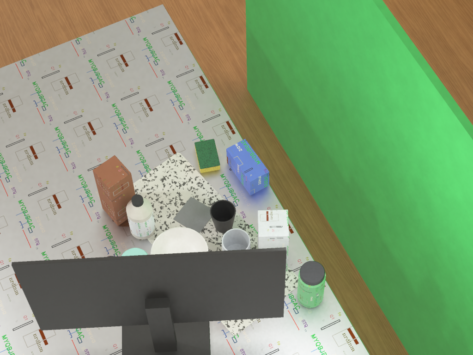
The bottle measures 7 cm across.
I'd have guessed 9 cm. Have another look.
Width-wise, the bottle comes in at 7 cm.
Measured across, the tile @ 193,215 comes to 8 cm.
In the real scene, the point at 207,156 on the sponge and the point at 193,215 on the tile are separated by 17 cm, point to point.
